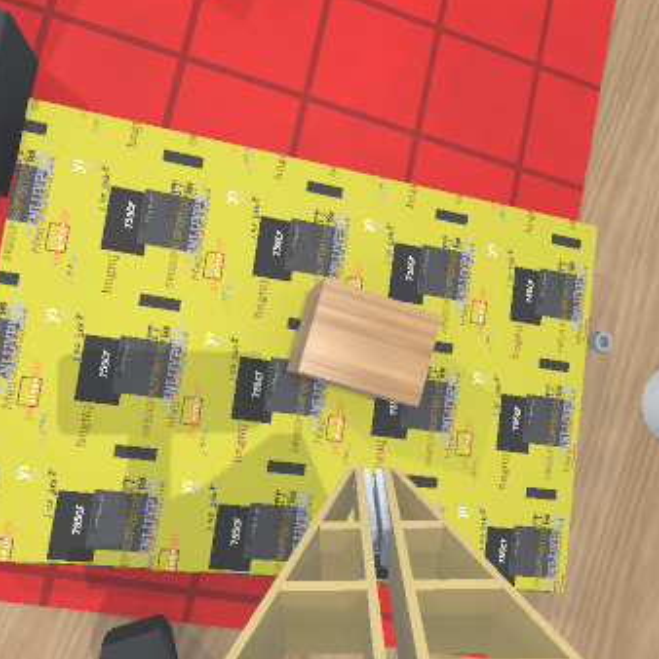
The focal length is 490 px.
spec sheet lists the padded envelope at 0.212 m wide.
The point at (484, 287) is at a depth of 0.222 m.
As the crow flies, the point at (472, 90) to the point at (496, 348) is 0.133 m.
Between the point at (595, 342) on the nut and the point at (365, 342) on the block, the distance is 0.147 m.
